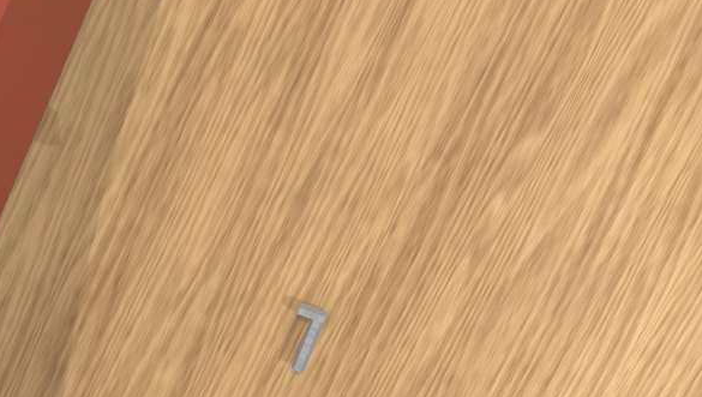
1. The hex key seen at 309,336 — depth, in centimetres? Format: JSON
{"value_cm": 28.4}
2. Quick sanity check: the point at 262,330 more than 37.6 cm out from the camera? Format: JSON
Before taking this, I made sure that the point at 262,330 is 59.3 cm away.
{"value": true}
